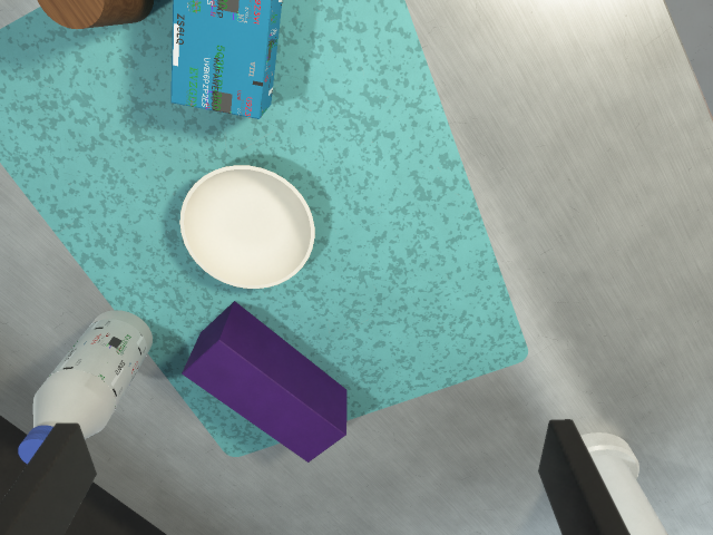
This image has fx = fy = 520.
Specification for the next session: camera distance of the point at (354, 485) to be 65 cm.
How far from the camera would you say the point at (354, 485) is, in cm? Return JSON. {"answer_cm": 58.7}
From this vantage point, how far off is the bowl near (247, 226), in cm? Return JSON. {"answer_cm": 43.6}
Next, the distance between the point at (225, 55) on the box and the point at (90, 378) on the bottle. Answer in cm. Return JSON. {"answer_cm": 26.2}
